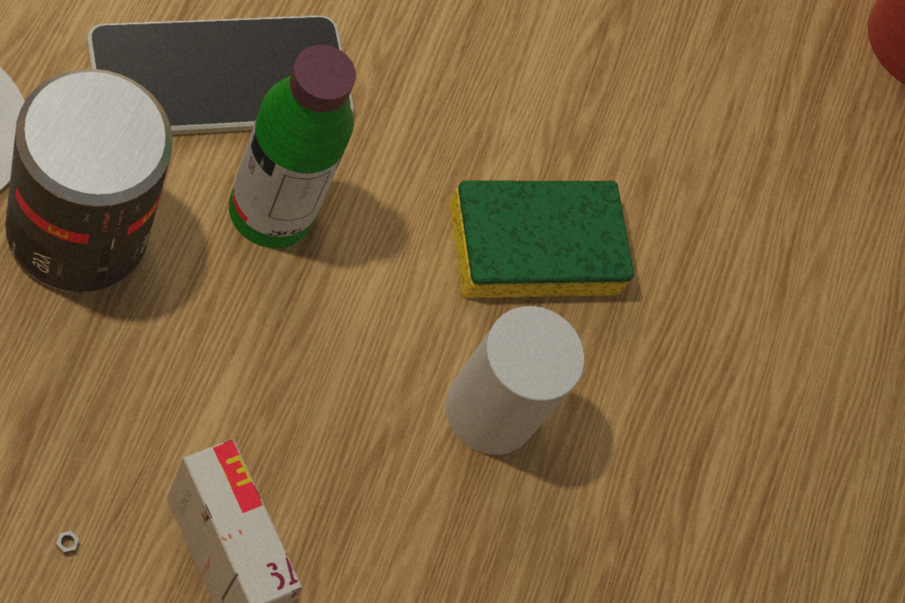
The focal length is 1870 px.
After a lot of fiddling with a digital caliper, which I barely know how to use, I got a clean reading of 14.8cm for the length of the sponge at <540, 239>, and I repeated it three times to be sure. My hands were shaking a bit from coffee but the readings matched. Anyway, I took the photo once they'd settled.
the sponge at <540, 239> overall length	14.8cm
